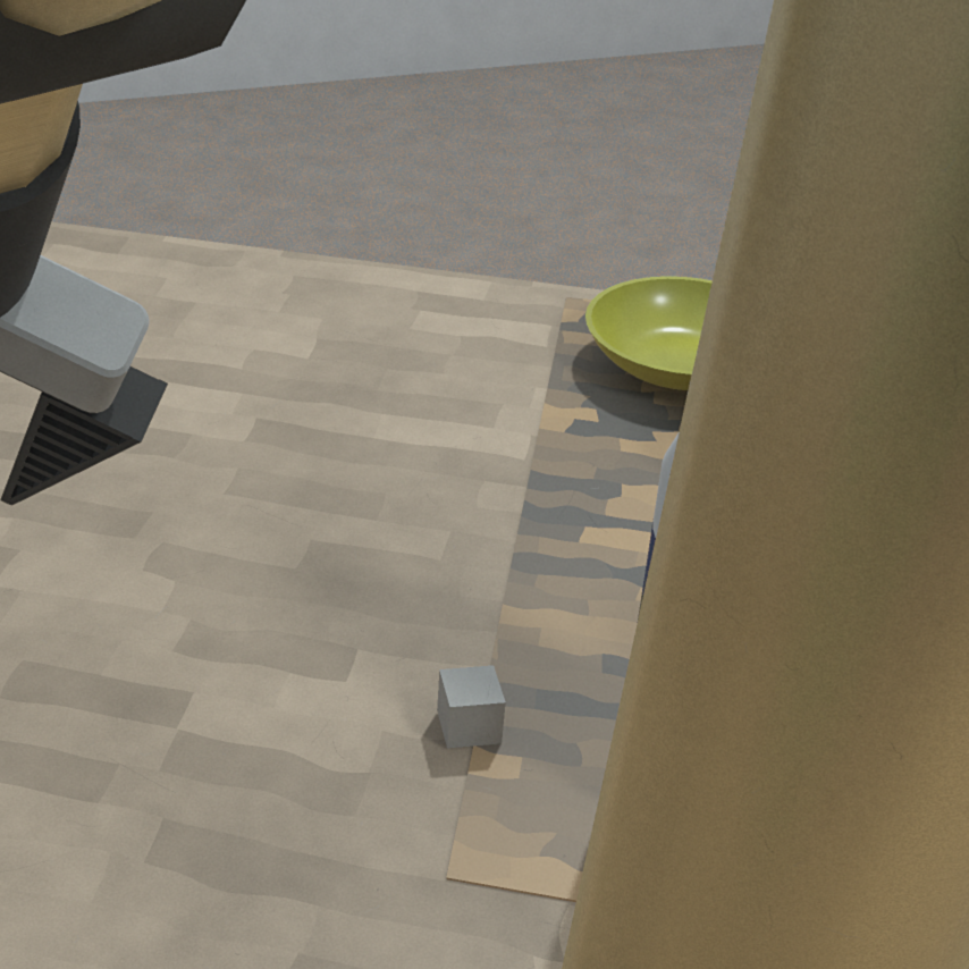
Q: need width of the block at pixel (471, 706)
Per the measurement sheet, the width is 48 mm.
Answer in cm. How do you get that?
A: Physical span = 4.8 cm (your figure)
No estimate is needed, so the answer is 4.8 cm.
